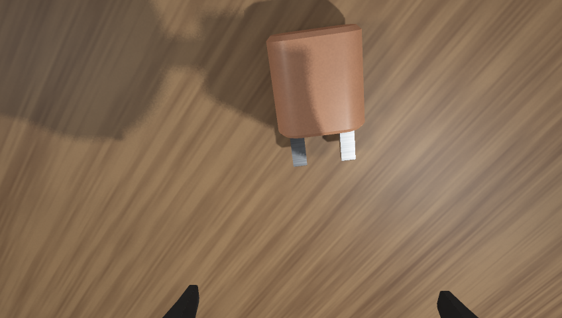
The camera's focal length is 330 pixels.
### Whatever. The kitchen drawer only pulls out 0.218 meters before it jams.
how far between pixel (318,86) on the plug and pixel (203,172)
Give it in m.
0.075

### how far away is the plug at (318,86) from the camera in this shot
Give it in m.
0.128

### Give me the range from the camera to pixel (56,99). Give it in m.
0.152

